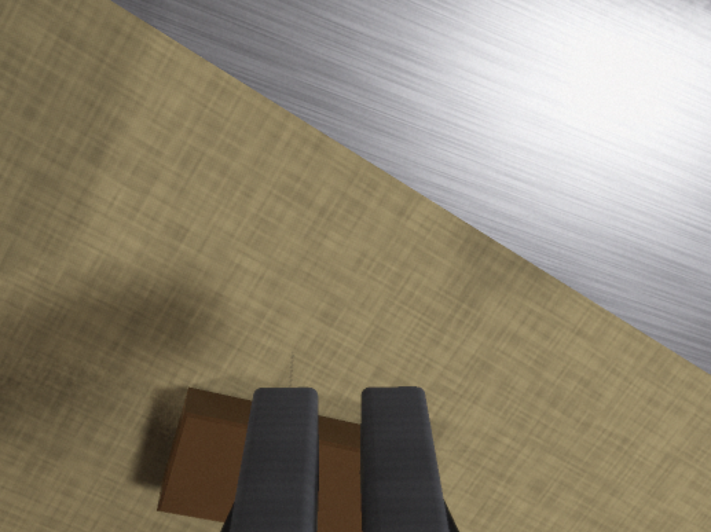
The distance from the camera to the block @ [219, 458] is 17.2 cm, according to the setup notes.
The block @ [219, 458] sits 17.2 cm from the camera.
